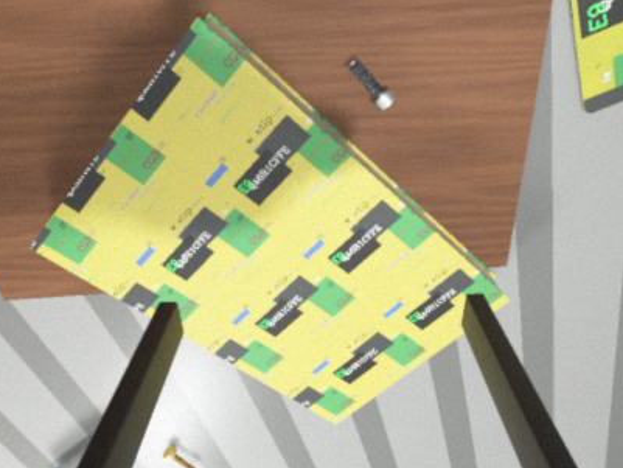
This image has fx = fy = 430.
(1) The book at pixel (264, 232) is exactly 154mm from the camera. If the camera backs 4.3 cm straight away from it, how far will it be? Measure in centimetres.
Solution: 19.7
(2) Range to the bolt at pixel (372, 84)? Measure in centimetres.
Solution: 13.8
